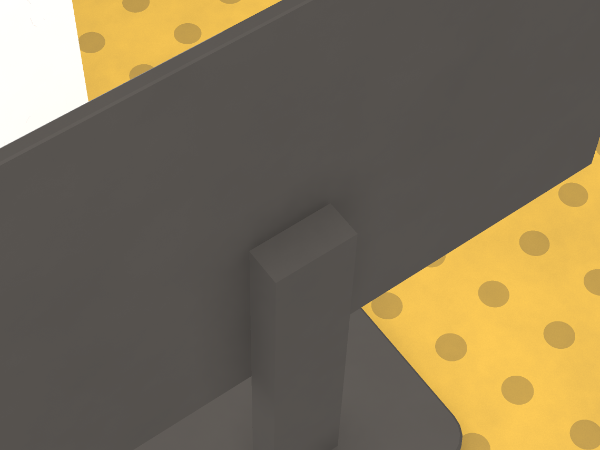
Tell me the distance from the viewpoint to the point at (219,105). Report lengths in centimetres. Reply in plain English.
The depth of the point at (219,105) is 67.4 cm.
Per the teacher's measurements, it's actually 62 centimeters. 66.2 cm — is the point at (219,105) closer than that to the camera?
yes
